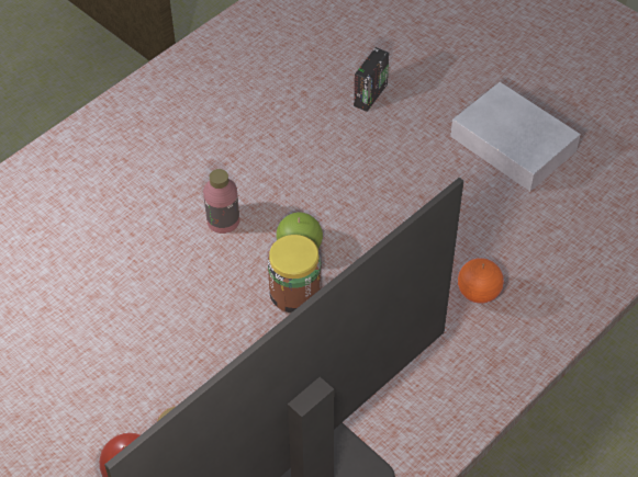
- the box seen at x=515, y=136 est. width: 18 centimeters
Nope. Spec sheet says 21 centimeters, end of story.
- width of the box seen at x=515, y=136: 21 centimeters
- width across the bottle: 6 centimeters
